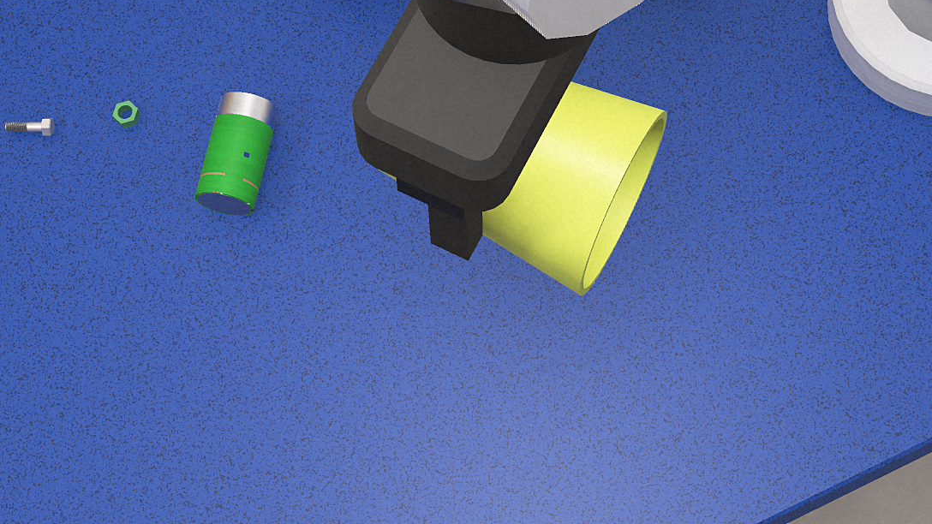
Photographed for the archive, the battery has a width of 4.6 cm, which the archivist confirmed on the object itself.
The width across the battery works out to 4.6 cm.
